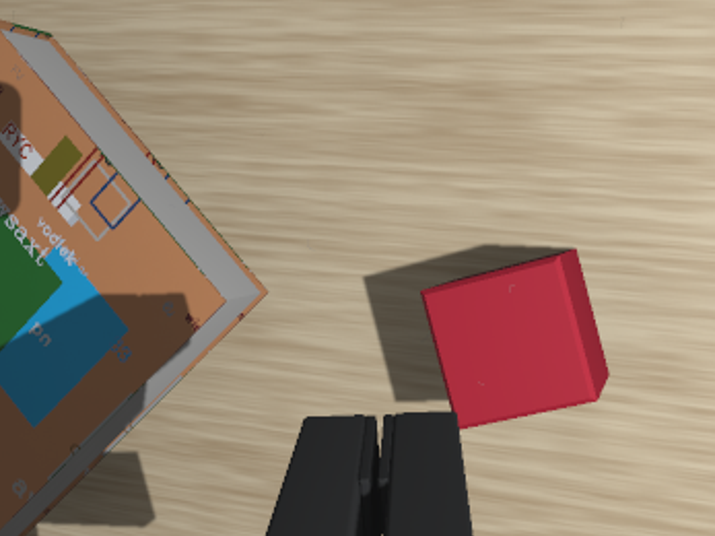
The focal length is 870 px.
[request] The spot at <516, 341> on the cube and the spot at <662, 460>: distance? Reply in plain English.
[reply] roughly 6.9cm
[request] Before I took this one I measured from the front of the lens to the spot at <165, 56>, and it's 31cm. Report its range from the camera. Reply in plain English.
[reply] The camera is 31cm from the spot at <165, 56>.
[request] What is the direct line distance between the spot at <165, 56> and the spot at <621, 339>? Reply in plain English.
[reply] It comes to 18.1cm.
